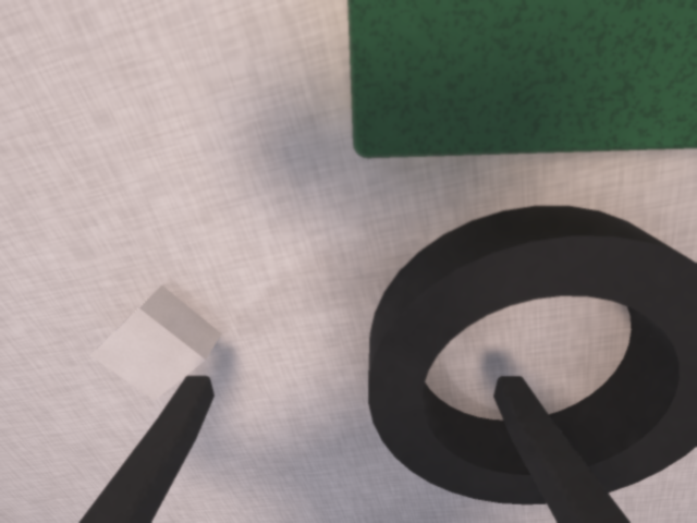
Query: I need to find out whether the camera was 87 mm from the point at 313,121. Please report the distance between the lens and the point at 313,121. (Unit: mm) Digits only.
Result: 109
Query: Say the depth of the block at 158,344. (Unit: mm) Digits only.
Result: 131
